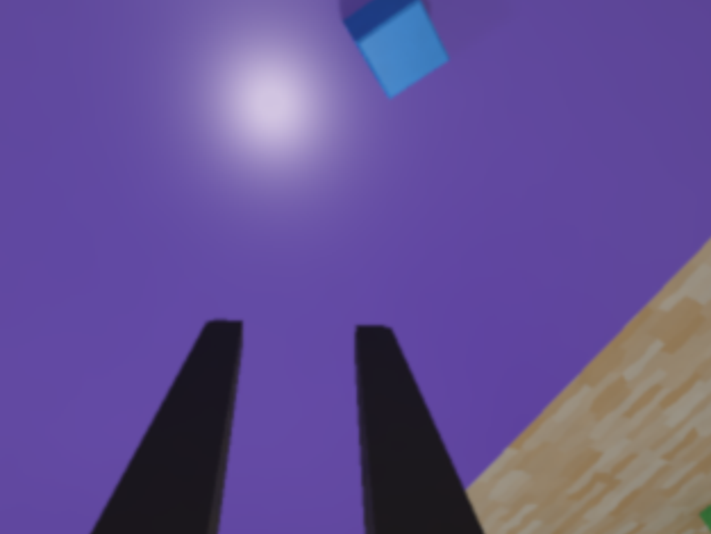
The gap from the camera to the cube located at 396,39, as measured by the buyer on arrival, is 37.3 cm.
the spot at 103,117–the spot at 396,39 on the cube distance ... 17.3 cm
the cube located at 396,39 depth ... 37.3 cm
